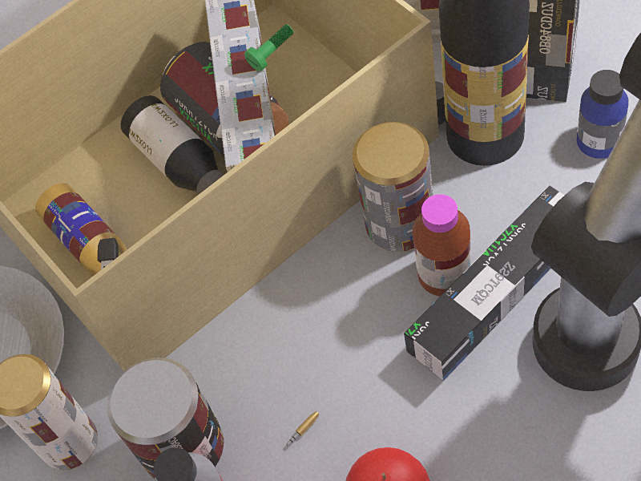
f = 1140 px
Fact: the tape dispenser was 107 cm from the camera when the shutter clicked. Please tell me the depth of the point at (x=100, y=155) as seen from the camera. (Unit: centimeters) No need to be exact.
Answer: 117 cm.
